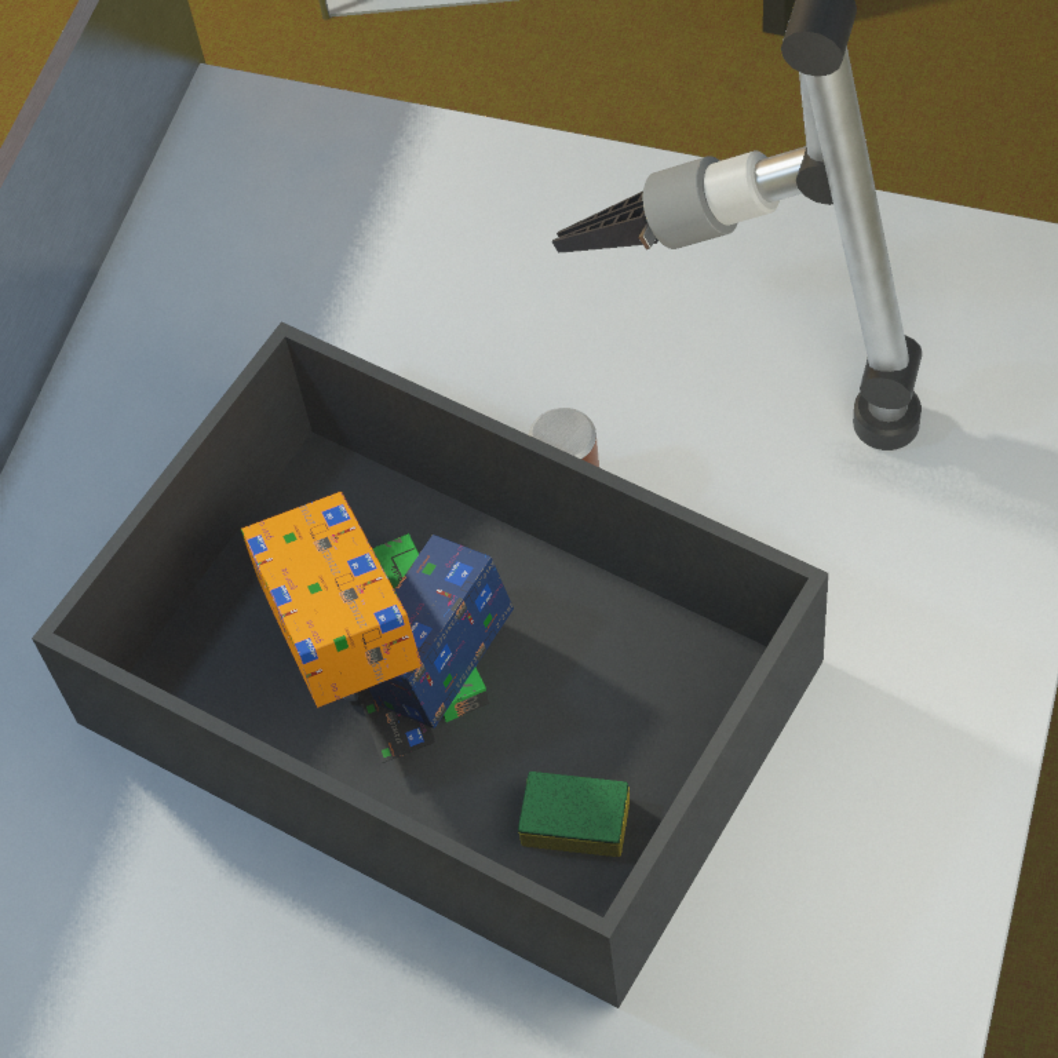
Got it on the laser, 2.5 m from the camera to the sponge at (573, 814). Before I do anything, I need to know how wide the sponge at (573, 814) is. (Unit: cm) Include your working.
Distance = 250.0 cm (from the question)
Edges: (569, 850), (578, 777)
Apparent size = √((578 - 569)² + (850 - 777)²) = 74 px
Focal length ≈ 2350 px
Physical size = distance × apparent size / focal length = 250.0 × 74 / 2350 = 7.9 cm
